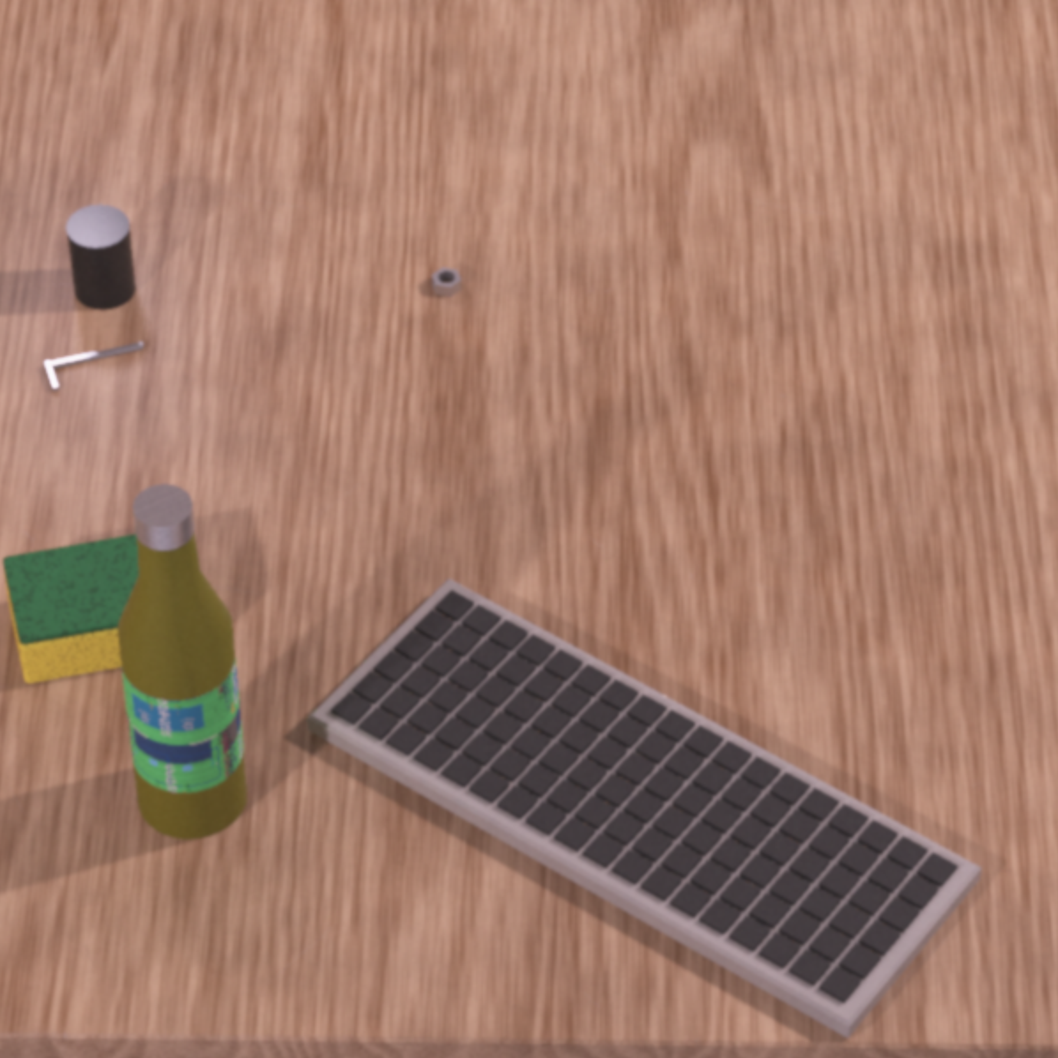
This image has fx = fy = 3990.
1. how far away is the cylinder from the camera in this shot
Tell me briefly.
Approximately 2.41 meters.
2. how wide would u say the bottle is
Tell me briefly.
Close to 0.06 meters.
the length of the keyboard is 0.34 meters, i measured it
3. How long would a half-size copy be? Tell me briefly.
That comes to 0.17 meters.
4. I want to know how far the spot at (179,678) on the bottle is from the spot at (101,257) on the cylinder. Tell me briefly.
I get 0.41 meters.
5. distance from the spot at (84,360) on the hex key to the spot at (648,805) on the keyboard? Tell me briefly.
Straight line: 0.47 meters.
